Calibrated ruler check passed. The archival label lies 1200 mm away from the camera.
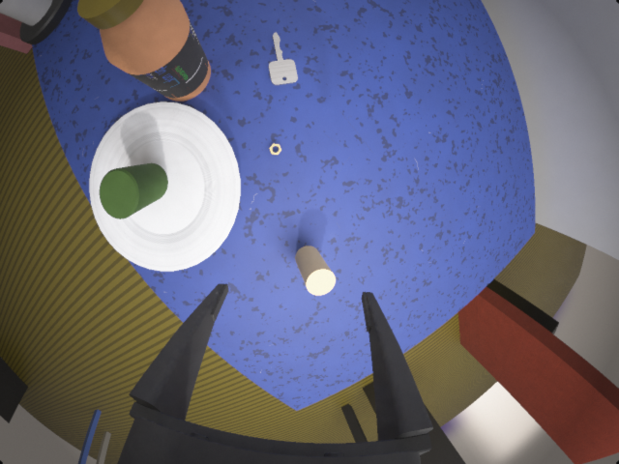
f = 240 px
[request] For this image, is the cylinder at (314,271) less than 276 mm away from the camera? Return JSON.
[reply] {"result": true}
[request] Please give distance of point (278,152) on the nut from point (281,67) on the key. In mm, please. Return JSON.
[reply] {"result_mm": 82}
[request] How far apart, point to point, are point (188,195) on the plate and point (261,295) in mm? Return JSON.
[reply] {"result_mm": 130}
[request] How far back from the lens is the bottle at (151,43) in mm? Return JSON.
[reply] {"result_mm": 72}
